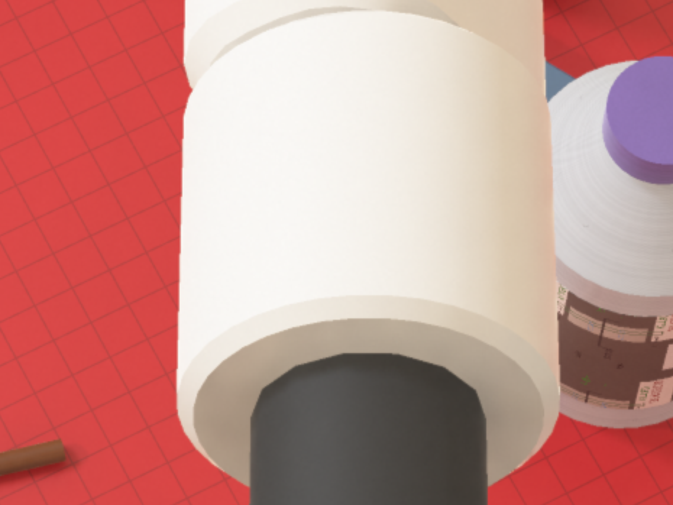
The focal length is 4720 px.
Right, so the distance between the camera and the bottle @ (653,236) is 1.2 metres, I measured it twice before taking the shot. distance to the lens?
1.2 metres

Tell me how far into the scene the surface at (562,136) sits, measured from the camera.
1.212 metres

